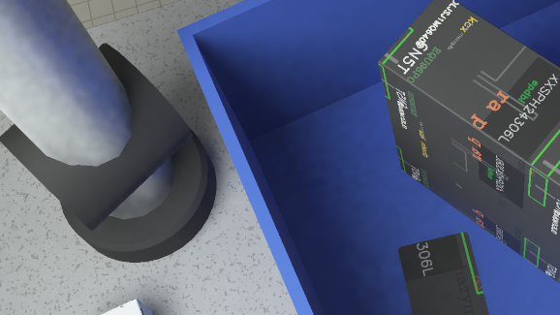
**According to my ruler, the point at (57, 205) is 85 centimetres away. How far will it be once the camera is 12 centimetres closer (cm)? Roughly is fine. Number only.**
73

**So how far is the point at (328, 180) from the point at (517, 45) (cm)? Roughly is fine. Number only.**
23

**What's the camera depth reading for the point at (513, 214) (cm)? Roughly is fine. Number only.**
69

